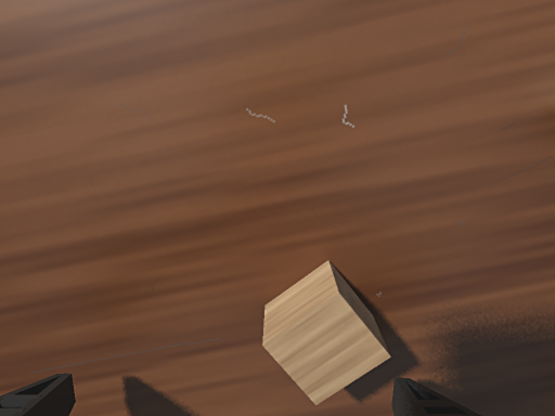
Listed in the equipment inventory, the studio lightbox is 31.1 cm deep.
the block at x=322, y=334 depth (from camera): 8.6 cm.
